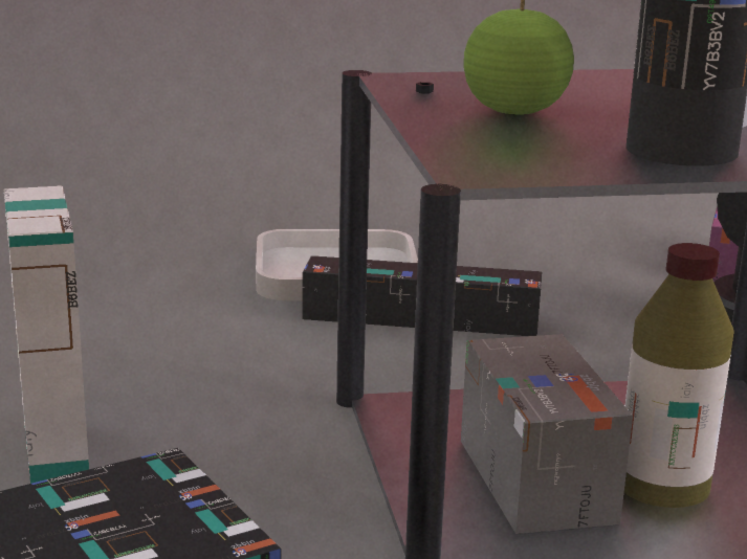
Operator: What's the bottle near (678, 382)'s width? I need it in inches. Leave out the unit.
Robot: 2.3
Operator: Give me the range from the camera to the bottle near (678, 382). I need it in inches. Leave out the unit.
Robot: 33
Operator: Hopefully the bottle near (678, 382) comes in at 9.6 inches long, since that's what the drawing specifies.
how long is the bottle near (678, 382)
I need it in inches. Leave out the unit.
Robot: 6.5
